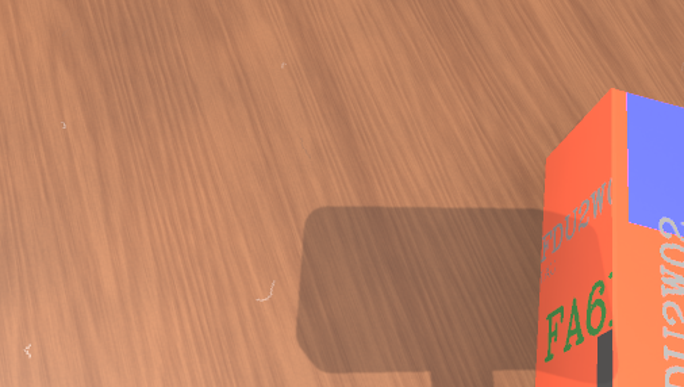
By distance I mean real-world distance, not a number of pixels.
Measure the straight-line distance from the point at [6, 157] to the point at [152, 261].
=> 5.4 cm
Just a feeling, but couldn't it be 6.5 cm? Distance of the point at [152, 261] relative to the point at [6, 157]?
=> 5.4 cm
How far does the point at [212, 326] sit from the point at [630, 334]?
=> 10.6 cm
